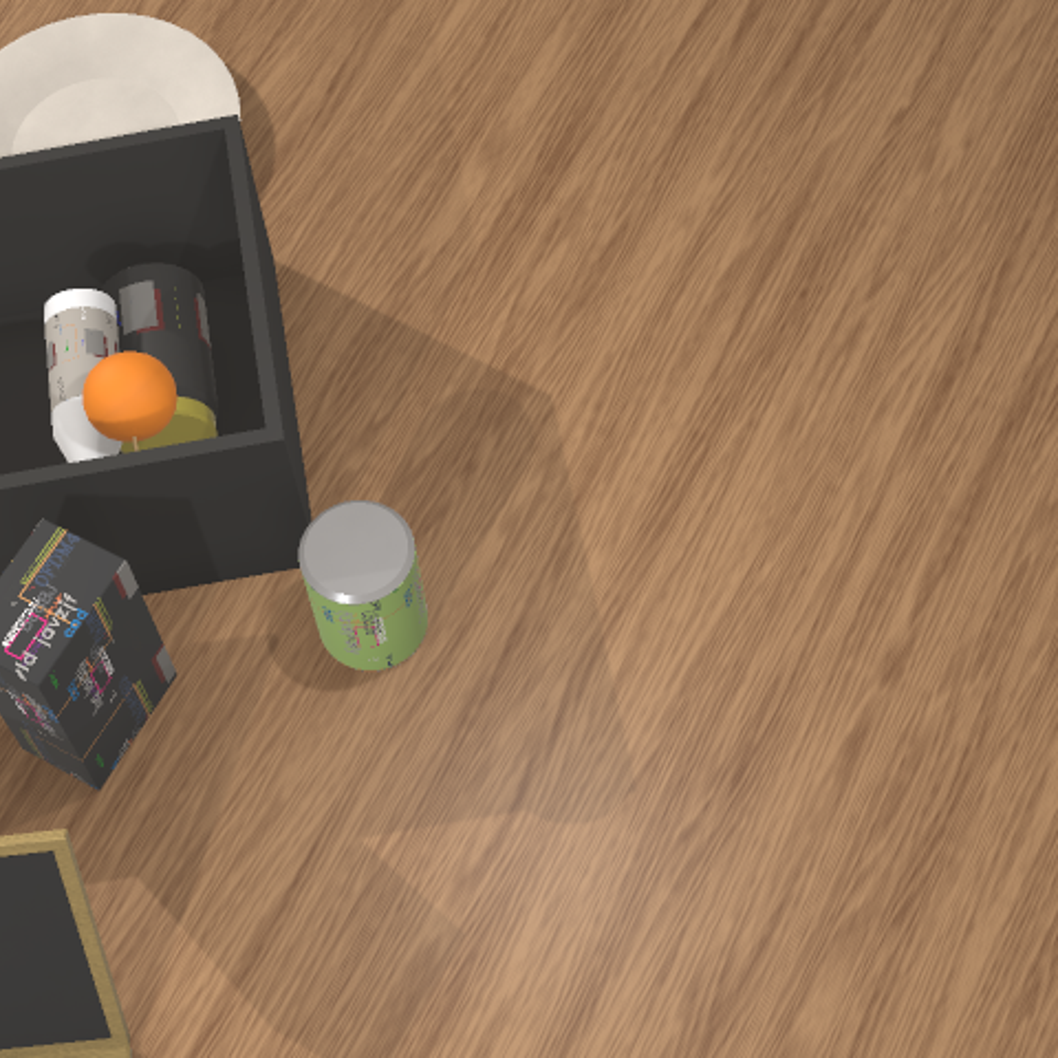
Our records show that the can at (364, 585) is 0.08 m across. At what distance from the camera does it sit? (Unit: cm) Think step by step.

Physical size ≈ 8.0 cm (from the question)
Endpoints: (312, 599), (419, 572)
Size in pixels = √((419 − 312)² + (599 − 572)²) = 110 px
Focal length ≈ 2150 px
Distance = focal length × physical size ÷ size in pixels = 2150 × 8.0 ÷ 110 = 156.4 cm
